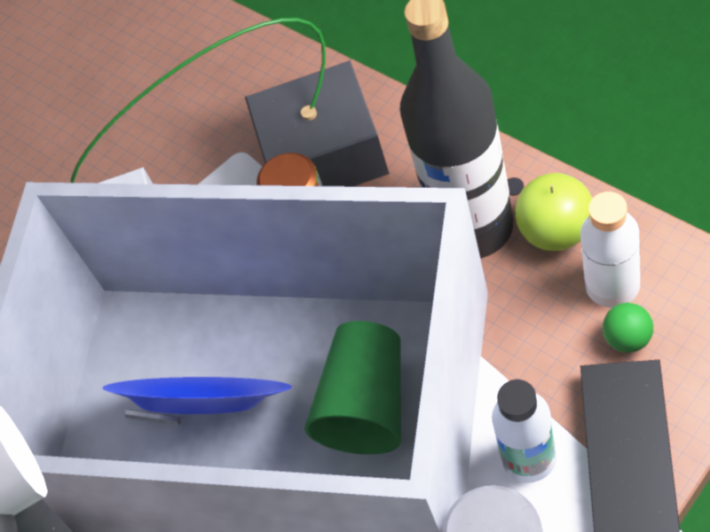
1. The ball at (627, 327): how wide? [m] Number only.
0.042
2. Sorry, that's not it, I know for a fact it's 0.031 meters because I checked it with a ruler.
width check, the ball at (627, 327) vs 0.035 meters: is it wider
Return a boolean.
false
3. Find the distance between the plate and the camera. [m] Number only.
0.889
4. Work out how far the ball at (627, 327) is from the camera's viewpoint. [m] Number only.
0.839
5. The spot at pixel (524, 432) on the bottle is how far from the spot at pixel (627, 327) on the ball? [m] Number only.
0.112
